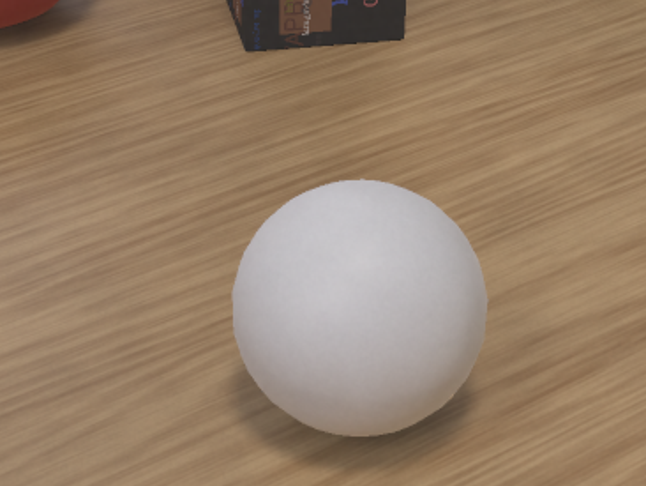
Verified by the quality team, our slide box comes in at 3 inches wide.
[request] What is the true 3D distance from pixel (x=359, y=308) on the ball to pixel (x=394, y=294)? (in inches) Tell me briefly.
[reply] About 0.3 inches.
